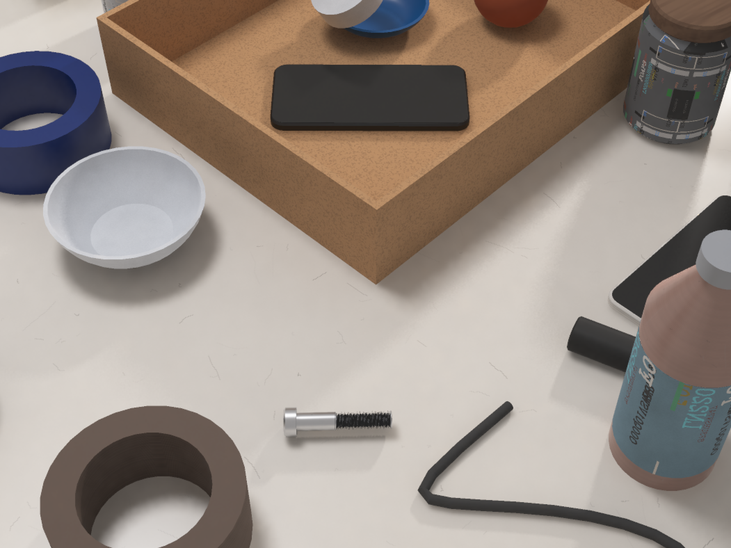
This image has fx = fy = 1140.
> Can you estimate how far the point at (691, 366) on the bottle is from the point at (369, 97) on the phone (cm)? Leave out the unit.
40.8
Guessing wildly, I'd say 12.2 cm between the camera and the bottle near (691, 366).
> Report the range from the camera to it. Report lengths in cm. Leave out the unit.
60.3
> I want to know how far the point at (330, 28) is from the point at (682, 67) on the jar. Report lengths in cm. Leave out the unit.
31.5
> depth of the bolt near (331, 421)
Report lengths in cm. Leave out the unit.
71
